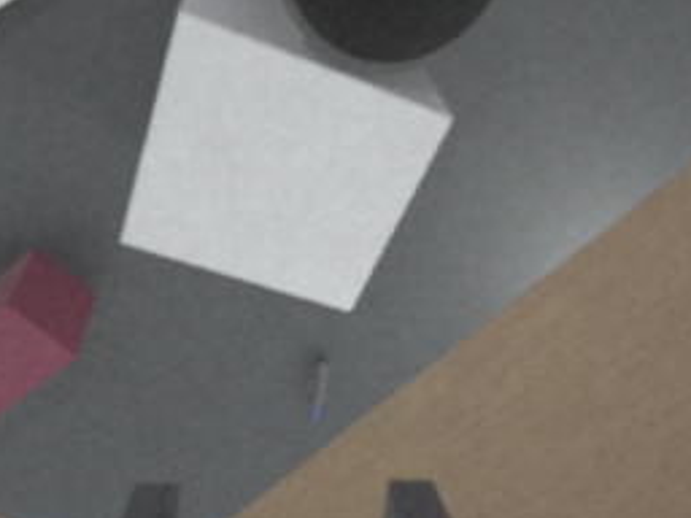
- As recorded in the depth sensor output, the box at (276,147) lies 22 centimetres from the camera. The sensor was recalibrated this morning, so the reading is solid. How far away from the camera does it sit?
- 22 centimetres
